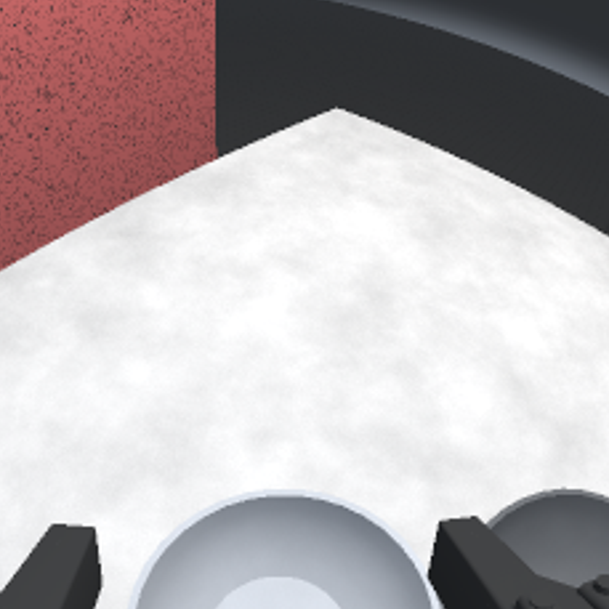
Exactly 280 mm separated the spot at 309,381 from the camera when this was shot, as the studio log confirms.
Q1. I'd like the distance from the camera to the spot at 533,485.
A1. About 246 mm.

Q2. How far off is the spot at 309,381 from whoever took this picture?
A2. 280 mm.

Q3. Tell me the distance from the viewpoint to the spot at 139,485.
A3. About 221 mm.

